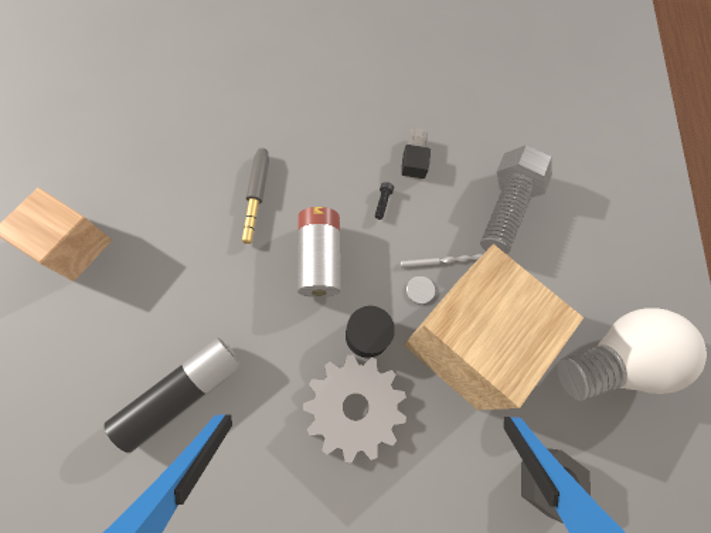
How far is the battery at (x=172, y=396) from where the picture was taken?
About 0.223 m

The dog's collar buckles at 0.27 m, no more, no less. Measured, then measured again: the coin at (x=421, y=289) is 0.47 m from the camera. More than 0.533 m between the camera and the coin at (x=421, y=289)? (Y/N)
N

